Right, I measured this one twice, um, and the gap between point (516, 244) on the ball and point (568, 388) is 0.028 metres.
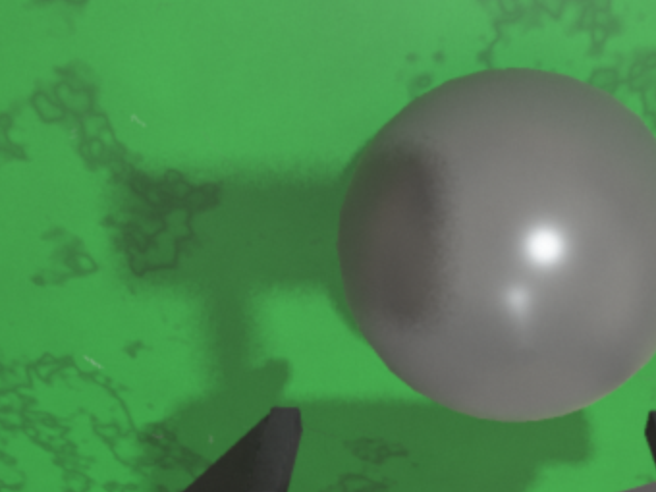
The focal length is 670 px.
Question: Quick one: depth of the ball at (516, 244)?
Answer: It's 0.096 metres away.

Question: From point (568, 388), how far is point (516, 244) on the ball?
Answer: 0.028 metres

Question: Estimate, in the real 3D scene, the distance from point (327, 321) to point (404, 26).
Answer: I get 0.083 metres.

